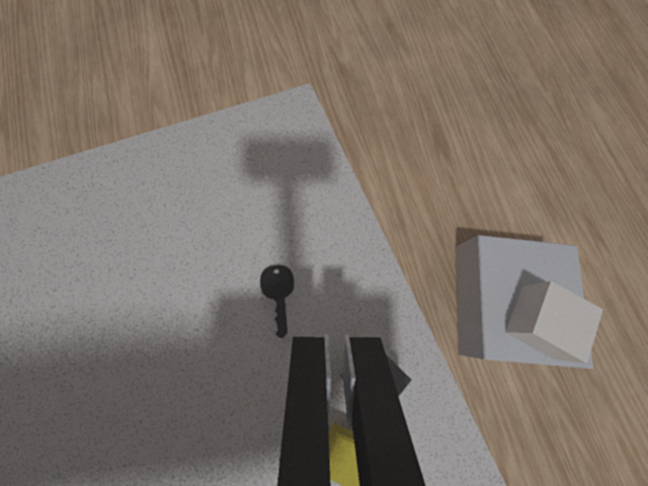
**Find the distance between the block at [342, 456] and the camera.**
18.1 cm

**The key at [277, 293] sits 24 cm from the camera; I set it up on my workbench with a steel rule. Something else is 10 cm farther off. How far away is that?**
34 cm

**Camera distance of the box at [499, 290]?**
22 cm

